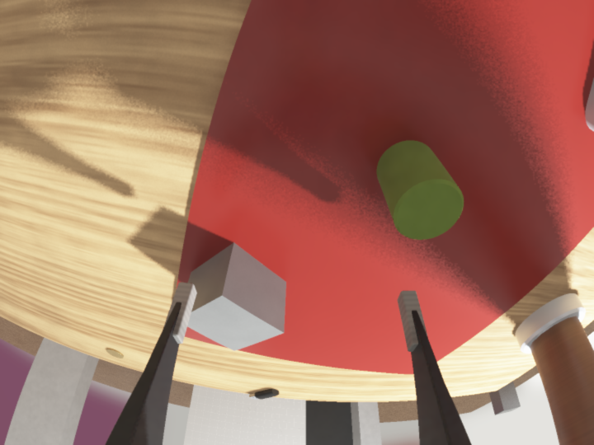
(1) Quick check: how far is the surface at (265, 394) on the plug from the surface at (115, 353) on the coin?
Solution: It's about 19 cm.
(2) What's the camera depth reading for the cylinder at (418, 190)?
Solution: Depth: 10 cm.
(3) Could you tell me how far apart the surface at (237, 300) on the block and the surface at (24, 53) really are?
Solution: Estimated: 18 cm.
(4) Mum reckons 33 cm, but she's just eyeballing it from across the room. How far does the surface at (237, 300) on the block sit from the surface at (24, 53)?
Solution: roughly 18 cm
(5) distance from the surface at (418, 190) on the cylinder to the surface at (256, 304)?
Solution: roughly 10 cm
